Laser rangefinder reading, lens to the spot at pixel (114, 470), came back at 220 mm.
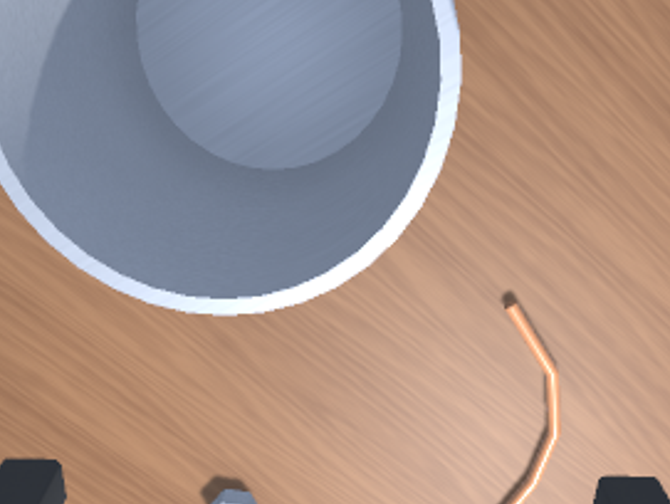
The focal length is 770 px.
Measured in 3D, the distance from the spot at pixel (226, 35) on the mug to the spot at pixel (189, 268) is 76 mm.
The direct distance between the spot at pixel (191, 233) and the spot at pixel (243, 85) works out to 58 mm.
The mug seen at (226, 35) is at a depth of 178 mm.
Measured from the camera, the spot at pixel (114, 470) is 220 mm away.
